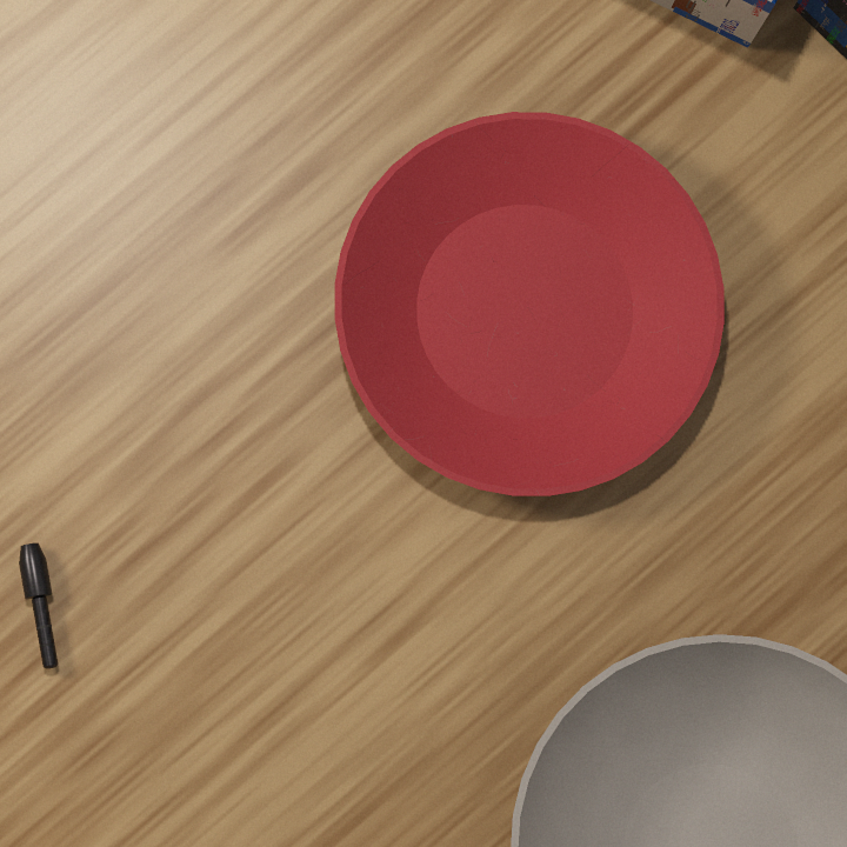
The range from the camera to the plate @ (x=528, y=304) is 4.6 feet.
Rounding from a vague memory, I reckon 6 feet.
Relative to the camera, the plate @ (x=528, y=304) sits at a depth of 4.6 feet.
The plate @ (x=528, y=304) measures 0.5 feet across.
